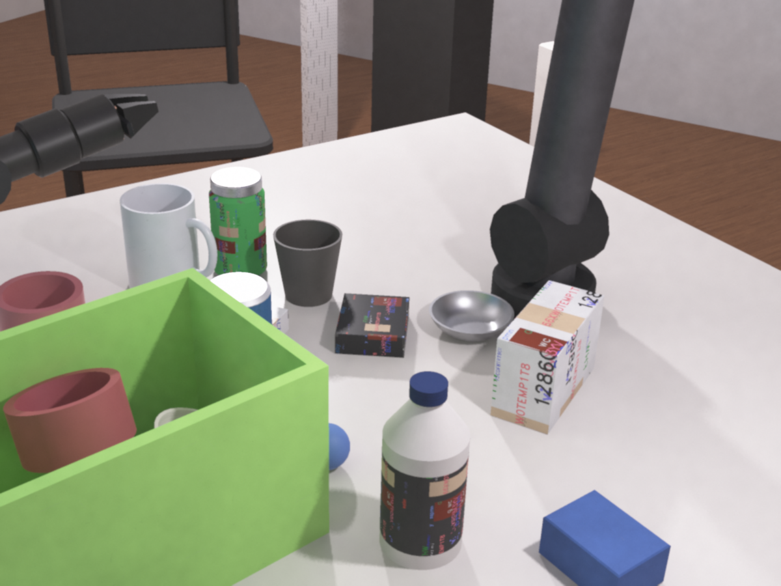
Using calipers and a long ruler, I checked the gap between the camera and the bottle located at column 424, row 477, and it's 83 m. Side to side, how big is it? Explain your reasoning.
83 m can't be right, so I'll go by the picture.
Distance ≈ 83.0 cm
Edges: (381, 468), (467, 471)
Apparent size = √((467 − 381)² + (471 − 468)²) = 86 px
Focal length ≈ 1050 px
Actual size = distance × apparent size / focal length = 83.0 × 86 / 1050 = 6.8 cm
